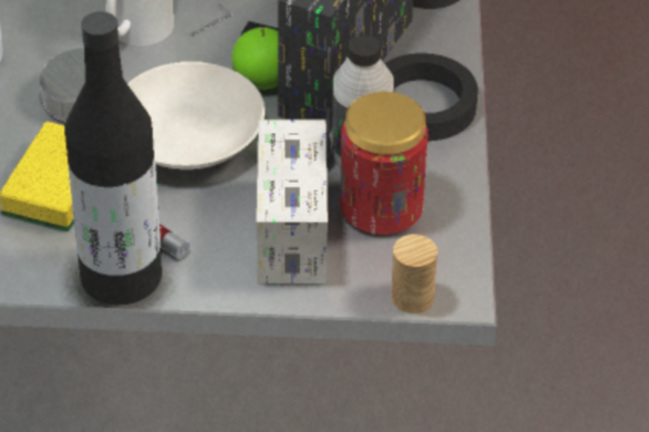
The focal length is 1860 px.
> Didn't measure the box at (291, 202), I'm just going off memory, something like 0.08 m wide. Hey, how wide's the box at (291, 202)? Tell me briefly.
Approximately 0.06 m.
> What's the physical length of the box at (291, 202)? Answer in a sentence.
It measures roughly 0.15 m.
